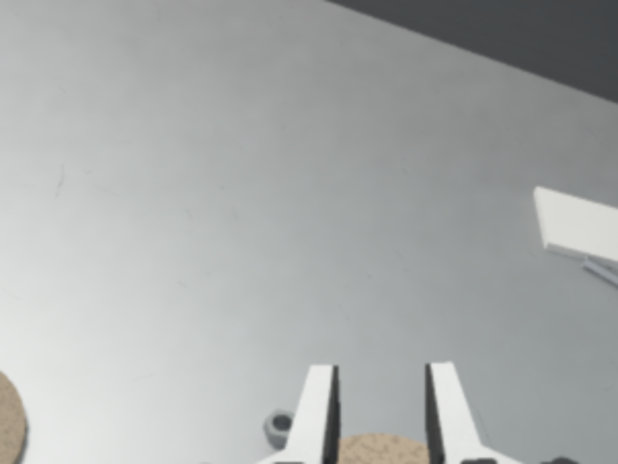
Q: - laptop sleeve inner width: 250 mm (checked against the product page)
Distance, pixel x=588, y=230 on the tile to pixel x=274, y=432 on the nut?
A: About 290 mm.
